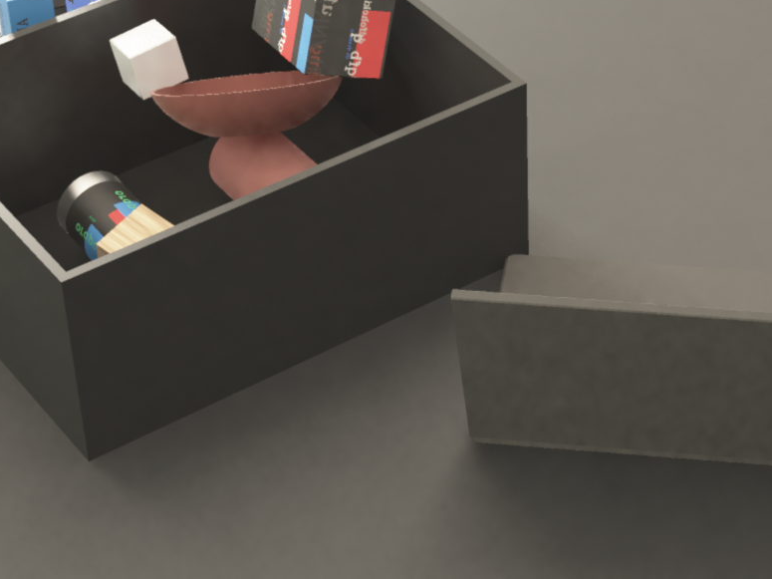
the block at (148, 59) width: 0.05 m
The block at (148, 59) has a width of 0.05 m.
